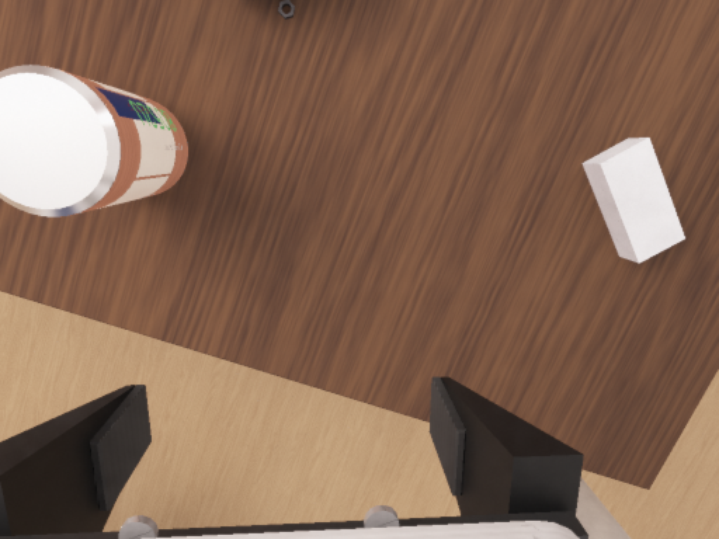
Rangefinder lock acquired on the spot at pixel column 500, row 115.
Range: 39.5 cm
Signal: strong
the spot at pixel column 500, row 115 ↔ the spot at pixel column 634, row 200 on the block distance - 13.1 cm
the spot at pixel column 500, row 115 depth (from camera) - 39.5 cm
